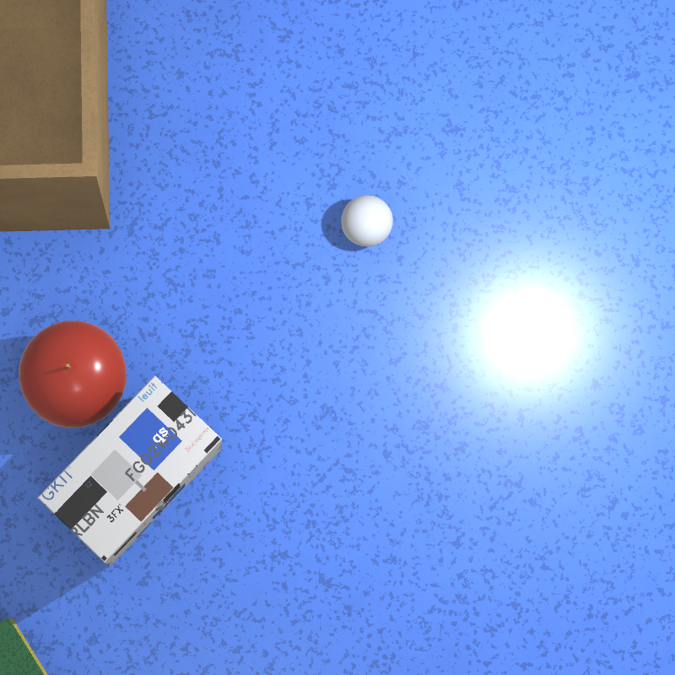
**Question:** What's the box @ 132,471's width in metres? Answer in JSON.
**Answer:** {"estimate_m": 0.07}

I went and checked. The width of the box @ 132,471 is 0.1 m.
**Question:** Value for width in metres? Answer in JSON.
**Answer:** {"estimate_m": 0.1}

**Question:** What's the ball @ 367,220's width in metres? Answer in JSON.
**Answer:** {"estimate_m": 0.05}

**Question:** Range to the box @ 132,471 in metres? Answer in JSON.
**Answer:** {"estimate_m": 1.79}

